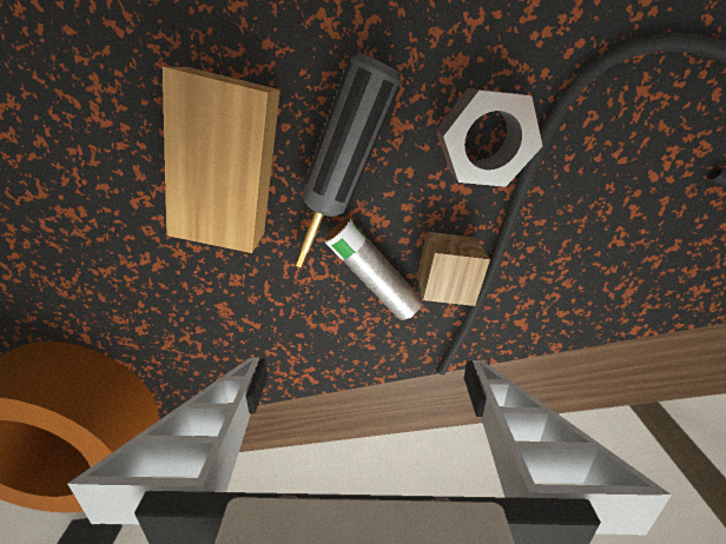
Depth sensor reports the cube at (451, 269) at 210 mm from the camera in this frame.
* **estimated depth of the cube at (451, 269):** 210 mm
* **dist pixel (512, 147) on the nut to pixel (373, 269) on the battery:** 100 mm
